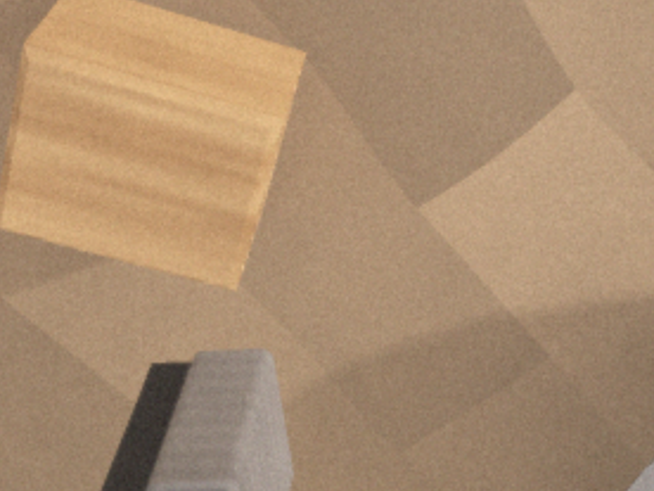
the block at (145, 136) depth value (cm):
19
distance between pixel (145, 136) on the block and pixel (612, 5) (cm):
7
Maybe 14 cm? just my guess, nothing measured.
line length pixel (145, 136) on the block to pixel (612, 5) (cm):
7
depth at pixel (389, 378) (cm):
24
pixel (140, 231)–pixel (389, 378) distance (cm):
6
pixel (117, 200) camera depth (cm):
20
